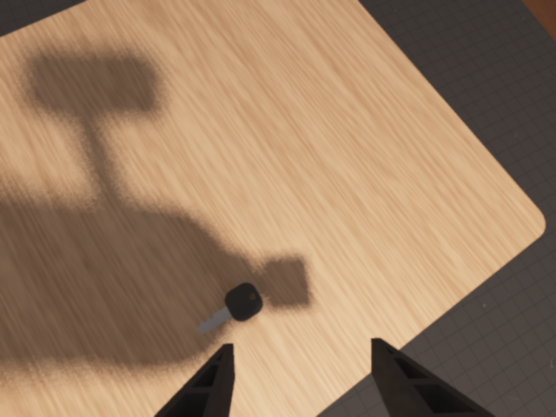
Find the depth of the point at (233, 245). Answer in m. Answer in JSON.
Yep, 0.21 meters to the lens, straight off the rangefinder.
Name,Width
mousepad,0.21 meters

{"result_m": 0.21}

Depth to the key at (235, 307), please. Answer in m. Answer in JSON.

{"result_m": 0.198}

